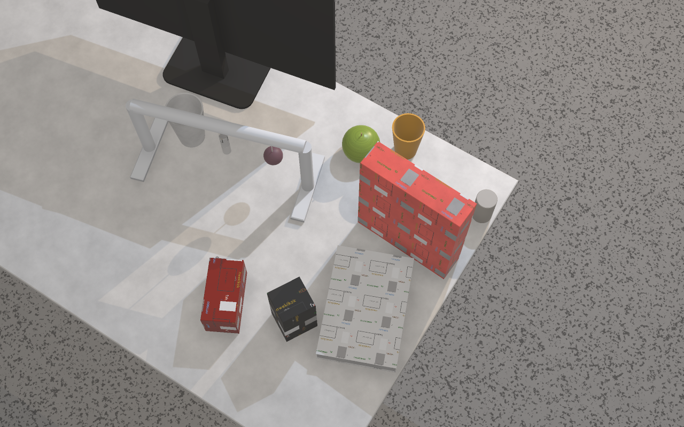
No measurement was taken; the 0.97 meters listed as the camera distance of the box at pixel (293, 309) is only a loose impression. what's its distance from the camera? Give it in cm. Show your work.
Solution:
Real size ≈ 7.8 cm
Edges: (274, 318), (311, 299)
Size in pixels = √((311 − 274)² + (318 − 299)²) = 42 px
Focal length ≈ 880 px
Depth = focal length × real size / size in pixels = 880 × 7.8 / 42 = 163.4 cm
